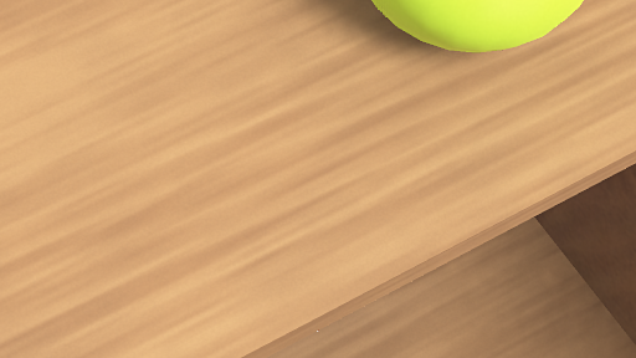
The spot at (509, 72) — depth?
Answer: 92.3cm or so.
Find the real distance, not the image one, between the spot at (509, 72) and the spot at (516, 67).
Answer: Approximately 0.3cm.
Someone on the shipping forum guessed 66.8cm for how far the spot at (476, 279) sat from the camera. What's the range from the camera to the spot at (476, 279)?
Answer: About 114.1cm.
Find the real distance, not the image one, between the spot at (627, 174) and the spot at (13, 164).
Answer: Straight line: 30.1cm.
